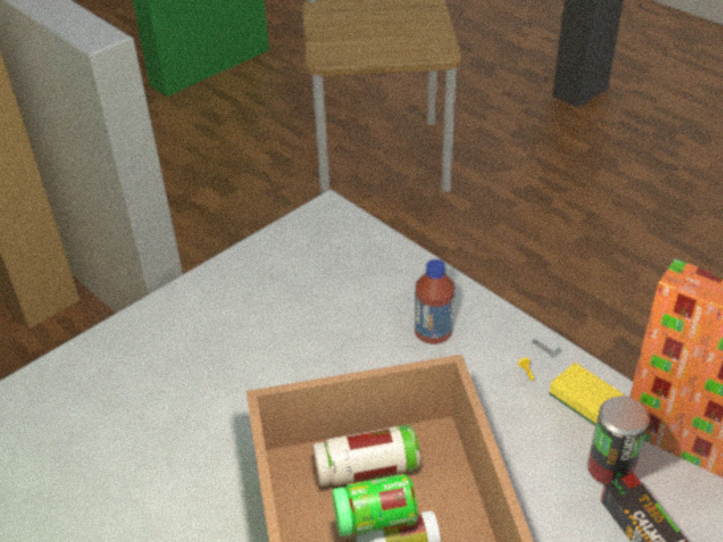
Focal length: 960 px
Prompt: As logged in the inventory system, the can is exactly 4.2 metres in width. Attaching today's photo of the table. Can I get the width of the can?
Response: 4.2 metres can't be right. It looks like about 0.06 metres.

